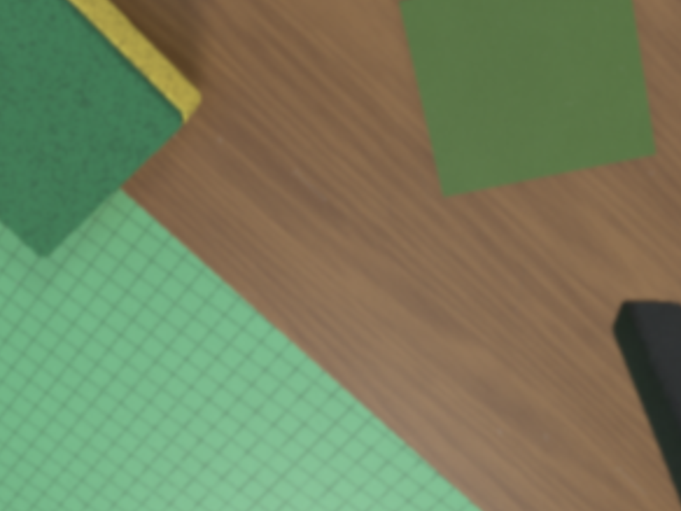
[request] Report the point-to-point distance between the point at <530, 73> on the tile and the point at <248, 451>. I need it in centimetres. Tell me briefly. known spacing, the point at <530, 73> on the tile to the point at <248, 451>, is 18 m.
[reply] Roughly 18 cm. The 18 m figure must have the wrong number or unit.
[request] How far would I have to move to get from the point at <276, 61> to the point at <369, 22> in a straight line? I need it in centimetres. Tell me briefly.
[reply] Roughly 3 cm.
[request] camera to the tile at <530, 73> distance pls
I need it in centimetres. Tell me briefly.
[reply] Depth: 31 cm.
